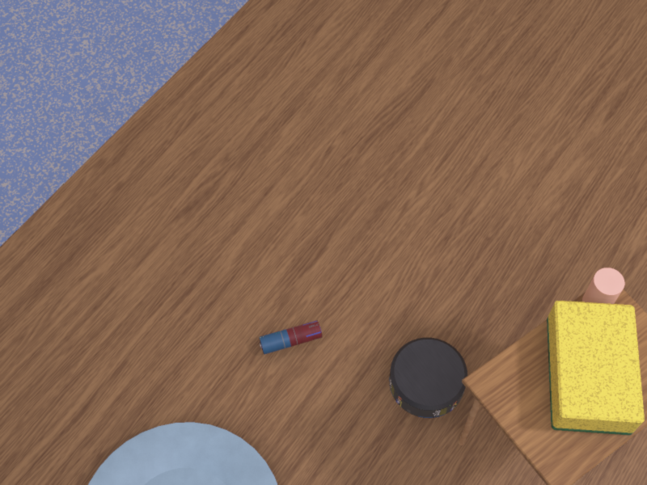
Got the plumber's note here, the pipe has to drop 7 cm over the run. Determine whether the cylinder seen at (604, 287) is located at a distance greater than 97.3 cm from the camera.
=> No.
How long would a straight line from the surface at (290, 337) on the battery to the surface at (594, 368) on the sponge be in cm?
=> 37.2
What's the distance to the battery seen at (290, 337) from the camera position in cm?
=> 106.1
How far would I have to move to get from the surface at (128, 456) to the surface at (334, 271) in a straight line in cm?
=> 31.9
